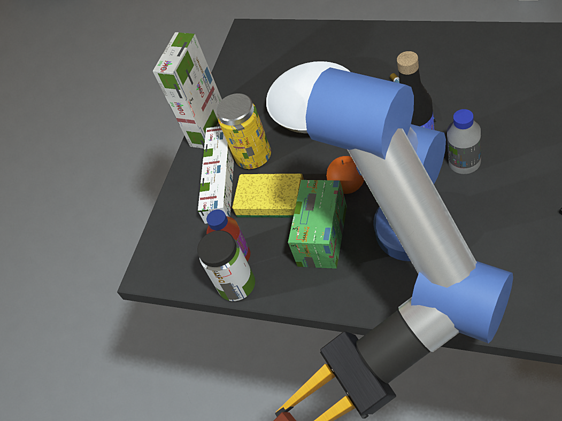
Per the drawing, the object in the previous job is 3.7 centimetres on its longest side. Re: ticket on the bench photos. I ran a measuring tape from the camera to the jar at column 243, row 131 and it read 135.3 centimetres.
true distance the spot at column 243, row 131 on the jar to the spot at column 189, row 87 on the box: 14.3 centimetres.
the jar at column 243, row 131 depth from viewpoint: 135.3 centimetres.
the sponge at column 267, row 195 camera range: 136.1 centimetres.
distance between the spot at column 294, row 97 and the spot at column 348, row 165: 27.2 centimetres.
